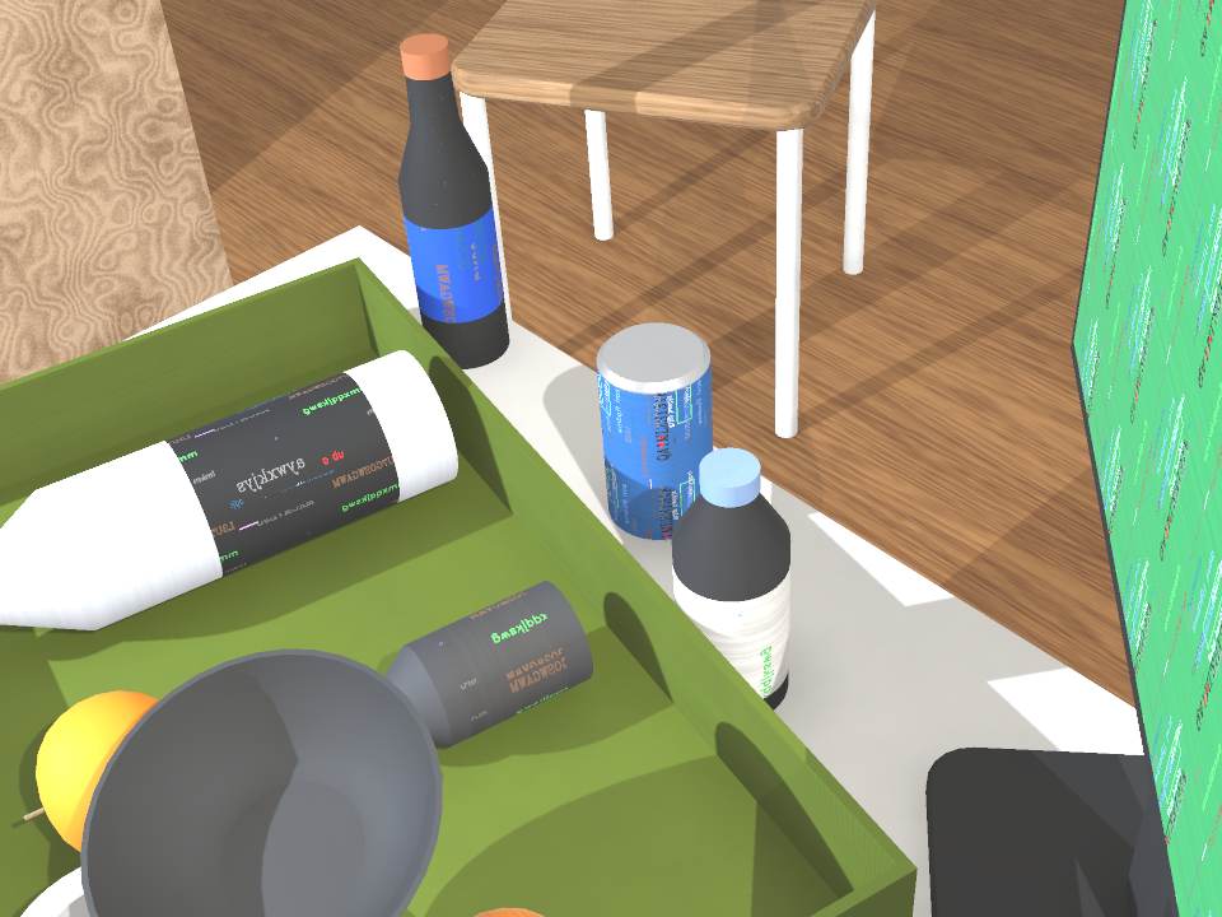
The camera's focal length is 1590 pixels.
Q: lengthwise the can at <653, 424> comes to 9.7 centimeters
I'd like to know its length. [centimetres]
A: 9.7
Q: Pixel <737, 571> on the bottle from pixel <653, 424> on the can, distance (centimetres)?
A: 10.7
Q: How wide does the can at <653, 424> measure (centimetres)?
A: 4.7
